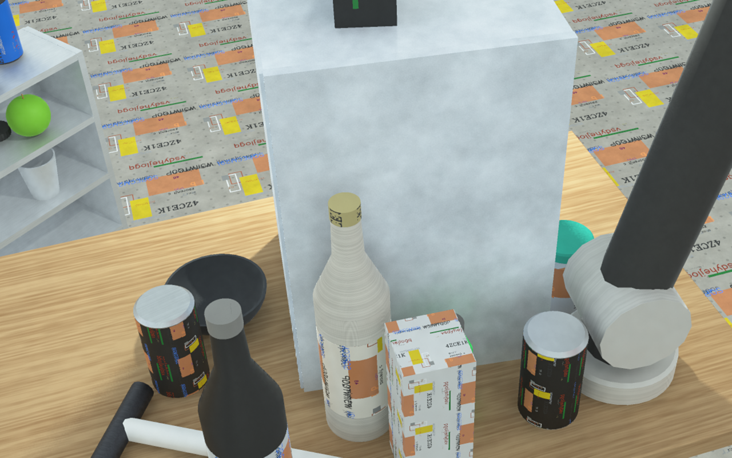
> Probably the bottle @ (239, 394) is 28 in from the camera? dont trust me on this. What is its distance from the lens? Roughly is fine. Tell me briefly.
Estimated at 34 in.
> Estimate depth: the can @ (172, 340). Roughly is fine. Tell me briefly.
Depth: 43 in.
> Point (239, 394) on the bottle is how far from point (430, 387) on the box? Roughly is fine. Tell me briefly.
About 7 in.
